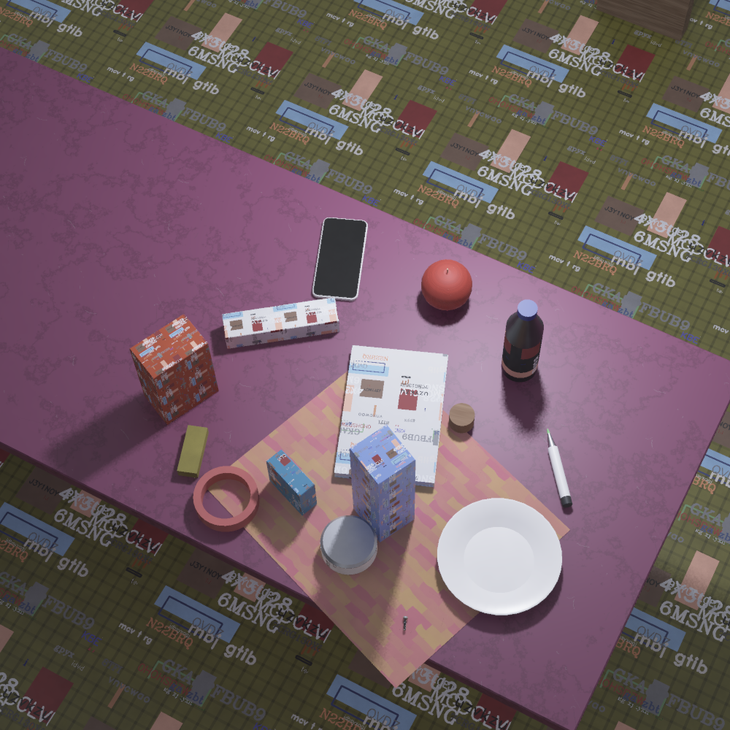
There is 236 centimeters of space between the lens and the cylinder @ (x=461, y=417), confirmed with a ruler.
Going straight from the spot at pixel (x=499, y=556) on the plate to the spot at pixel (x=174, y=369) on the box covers 56 centimeters.
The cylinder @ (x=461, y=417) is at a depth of 236 centimeters.
